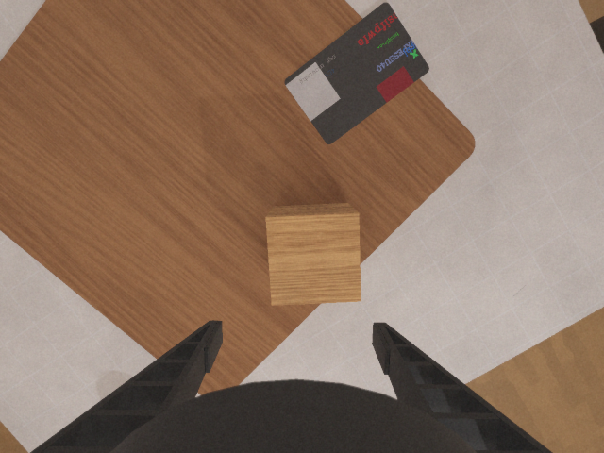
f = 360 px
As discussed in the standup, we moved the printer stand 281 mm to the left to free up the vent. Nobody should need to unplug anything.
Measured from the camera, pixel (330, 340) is 282 mm away.
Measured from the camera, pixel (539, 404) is 963 mm away.
